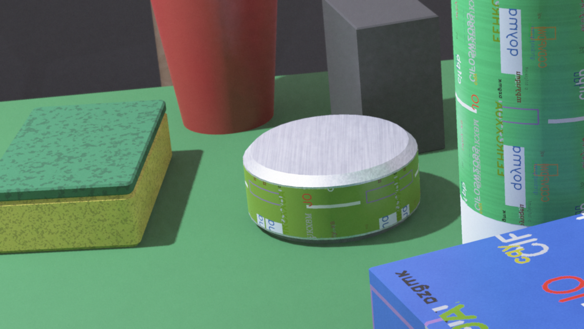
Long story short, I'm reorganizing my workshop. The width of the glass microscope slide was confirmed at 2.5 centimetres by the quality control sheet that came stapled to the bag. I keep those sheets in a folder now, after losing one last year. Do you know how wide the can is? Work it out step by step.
Depth ≈ 67.4 cm
Edges: (246, 187), (419, 170)
Apparent size = √((419 - 246)² + (187 - 170)²) = 174 px
Focal length ≈ 1410 px
Physical size = depth × apparent size / focal length = 67.4 × 174 / 1410 = 8.3 cm
